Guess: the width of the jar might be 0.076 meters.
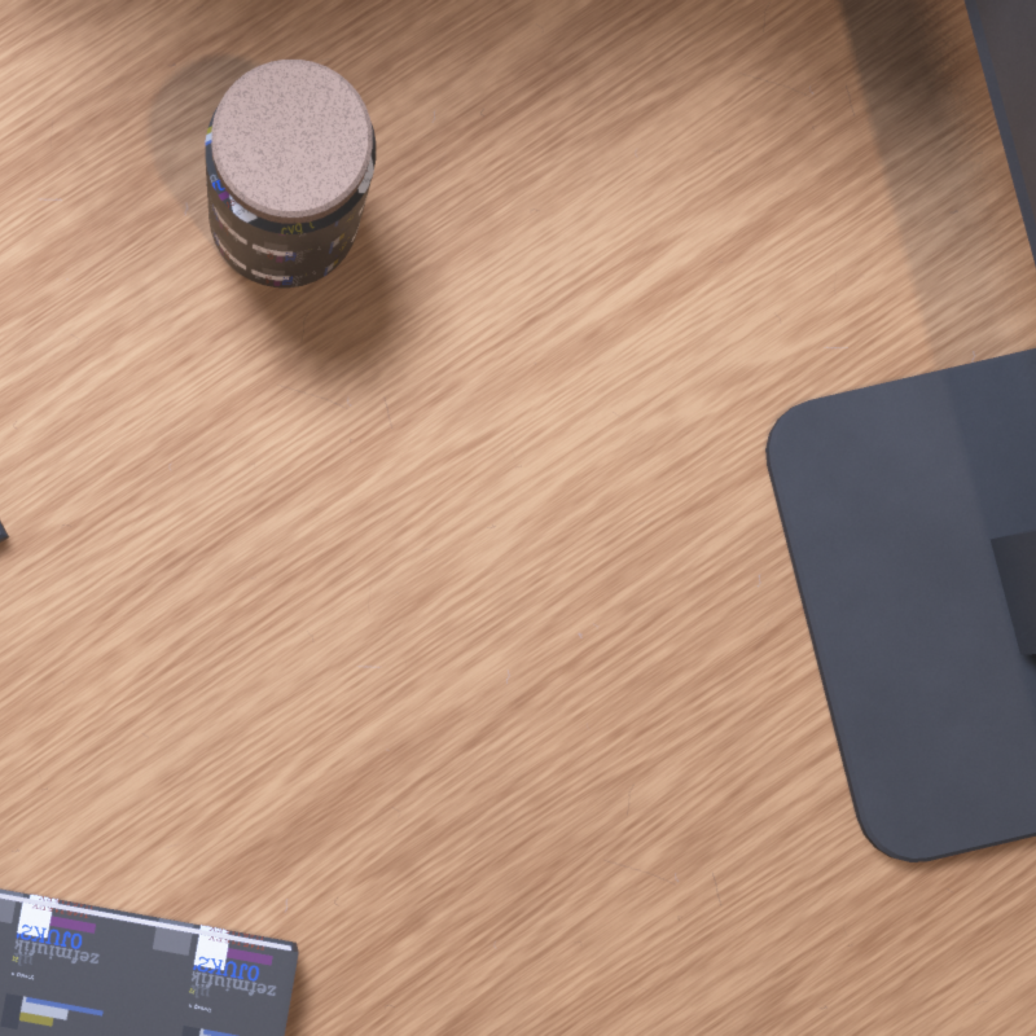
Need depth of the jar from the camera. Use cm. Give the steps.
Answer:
Physical span ≈ 6.9 cm
Edges: (206, 173), (372, 173)
Span in pixels = 372 - 206 = 166 px
Focal length ≈ 1940 px
Depth = focal length * physical span / span in pixels = 1940 * 6.9 / 166 = 80.6 cm
